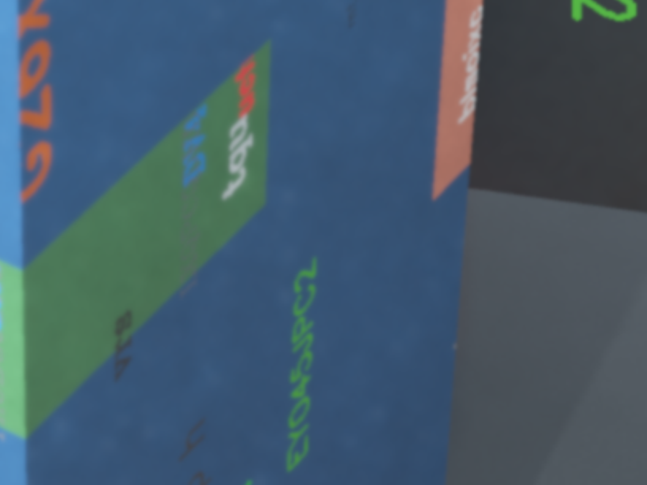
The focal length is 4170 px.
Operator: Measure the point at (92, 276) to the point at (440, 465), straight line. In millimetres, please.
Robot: 115
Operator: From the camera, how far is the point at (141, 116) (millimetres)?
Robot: 409
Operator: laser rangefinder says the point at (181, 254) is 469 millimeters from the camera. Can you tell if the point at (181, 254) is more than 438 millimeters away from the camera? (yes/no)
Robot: Yes.
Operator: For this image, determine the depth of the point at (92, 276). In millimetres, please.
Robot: 452
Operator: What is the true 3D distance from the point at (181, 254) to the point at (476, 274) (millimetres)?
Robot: 197
